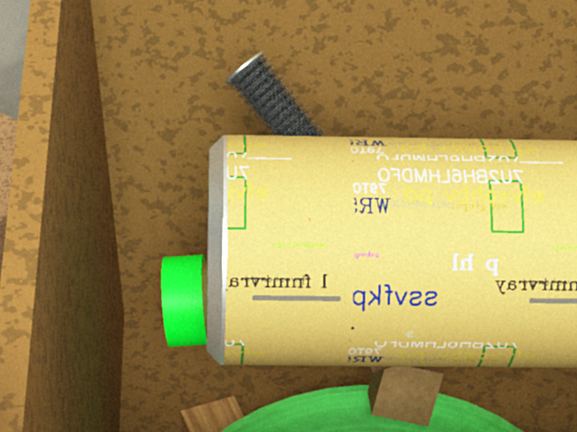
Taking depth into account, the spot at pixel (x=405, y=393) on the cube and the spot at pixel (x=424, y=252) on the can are 17.2 cm apart.
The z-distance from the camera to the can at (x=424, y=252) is 58.4 cm.
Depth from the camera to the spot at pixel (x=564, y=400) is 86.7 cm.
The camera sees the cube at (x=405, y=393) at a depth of 78.8 cm.
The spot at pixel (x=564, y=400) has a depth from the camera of 86.7 cm.
